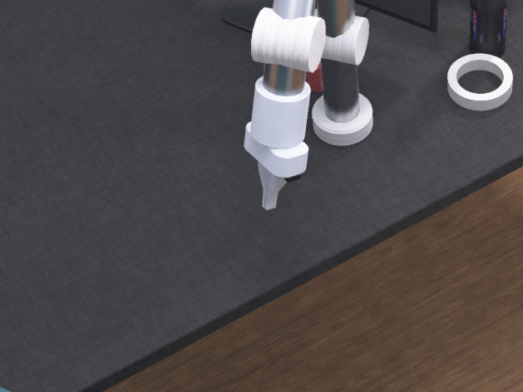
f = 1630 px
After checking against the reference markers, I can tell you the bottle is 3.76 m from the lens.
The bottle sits 3.76 m from the camera.
